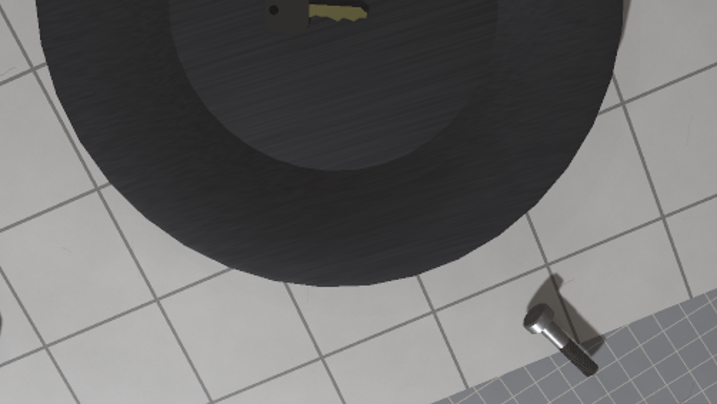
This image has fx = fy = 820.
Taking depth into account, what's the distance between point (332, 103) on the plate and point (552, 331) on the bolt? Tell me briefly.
Straight-line distance, point (332, 103) on the plate to point (552, 331) on the bolt: 148 millimetres.
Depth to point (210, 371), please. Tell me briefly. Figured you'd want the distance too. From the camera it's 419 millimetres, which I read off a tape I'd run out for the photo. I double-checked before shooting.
The distance from the camera to point (210, 371) is 419 millimetres.
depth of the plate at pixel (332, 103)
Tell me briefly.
Measured from the camera, the plate at pixel (332, 103) is 381 millimetres away.
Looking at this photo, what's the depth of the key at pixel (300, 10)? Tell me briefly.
The key at pixel (300, 10) is at a depth of 367 millimetres.
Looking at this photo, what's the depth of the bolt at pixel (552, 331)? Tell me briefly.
The distance from the camera to the bolt at pixel (552, 331) is 401 millimetres.
